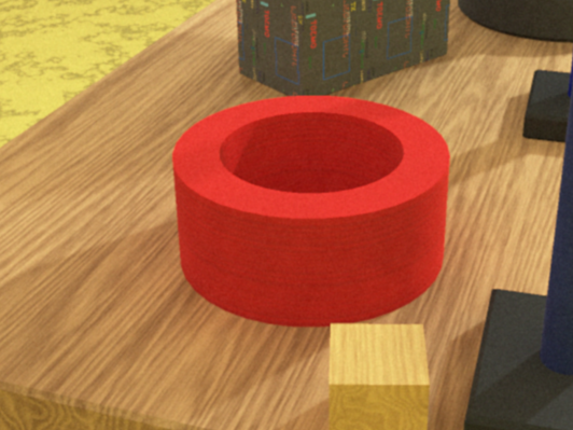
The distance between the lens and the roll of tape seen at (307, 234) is 14 inches.
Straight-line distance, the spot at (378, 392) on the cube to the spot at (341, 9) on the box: 12 inches.
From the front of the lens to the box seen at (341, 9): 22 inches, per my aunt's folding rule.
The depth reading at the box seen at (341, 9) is 22 inches.
